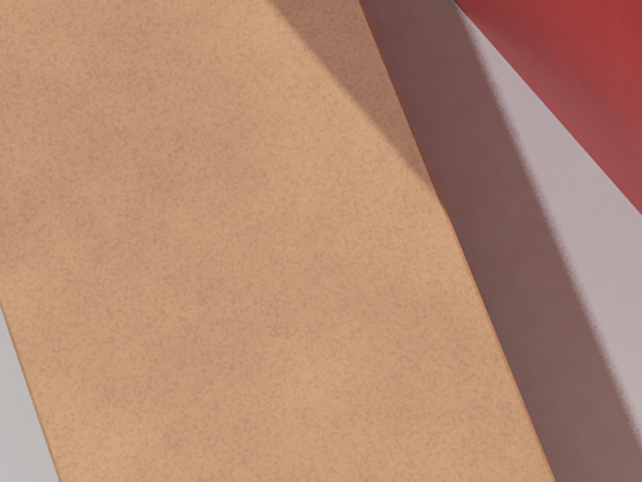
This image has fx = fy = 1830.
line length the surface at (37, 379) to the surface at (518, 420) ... 11 centimetres
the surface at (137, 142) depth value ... 43.2 centimetres
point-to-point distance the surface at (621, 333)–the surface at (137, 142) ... 13.4 centimetres
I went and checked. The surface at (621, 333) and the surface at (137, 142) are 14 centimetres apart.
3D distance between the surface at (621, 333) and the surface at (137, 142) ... 14 centimetres
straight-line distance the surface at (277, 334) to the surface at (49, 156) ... 7.2 centimetres
